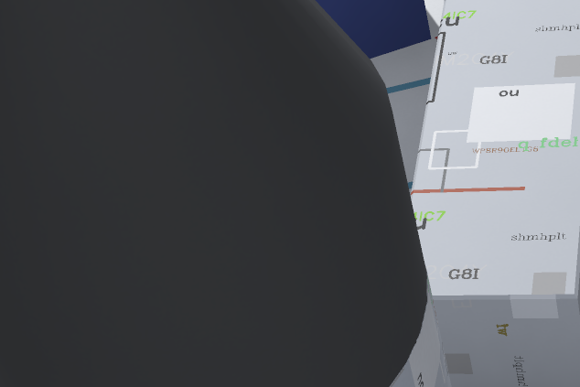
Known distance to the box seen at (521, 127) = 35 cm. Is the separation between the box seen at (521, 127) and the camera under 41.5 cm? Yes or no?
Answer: yes
